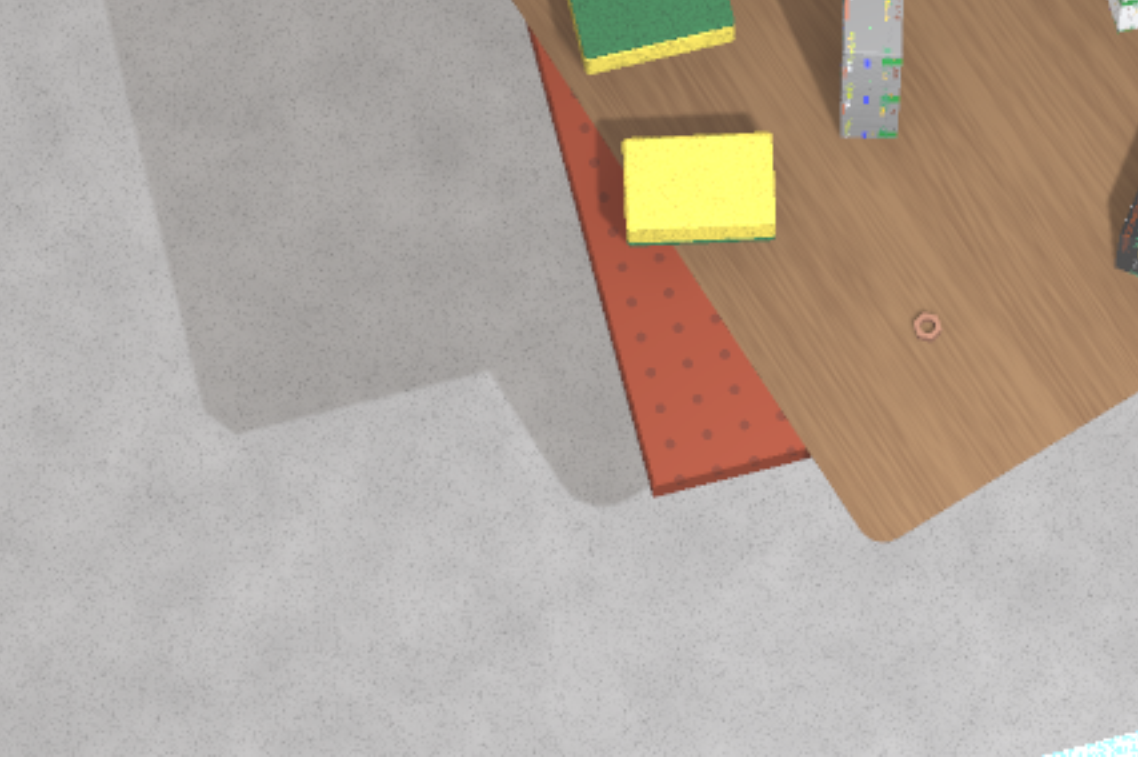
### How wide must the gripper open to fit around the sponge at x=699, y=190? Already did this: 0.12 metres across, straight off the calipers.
Using the given value, 0.12 metres.

